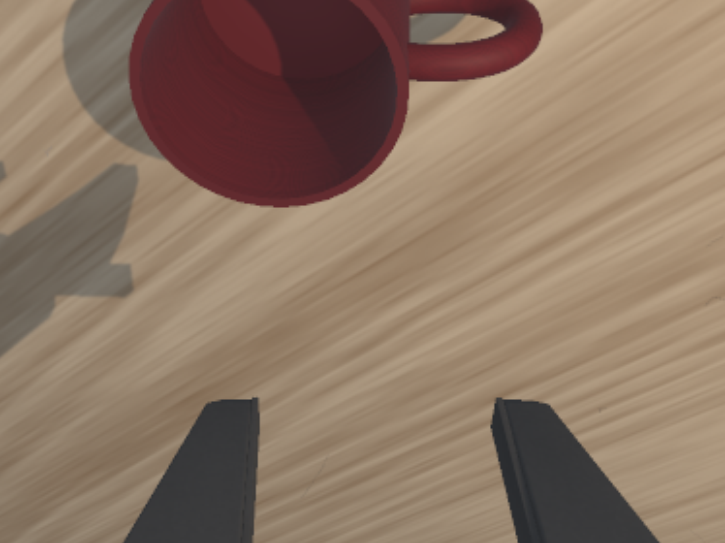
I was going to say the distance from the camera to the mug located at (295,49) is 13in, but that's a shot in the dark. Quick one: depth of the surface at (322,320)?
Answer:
14.7in
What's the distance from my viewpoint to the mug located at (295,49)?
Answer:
11.2in
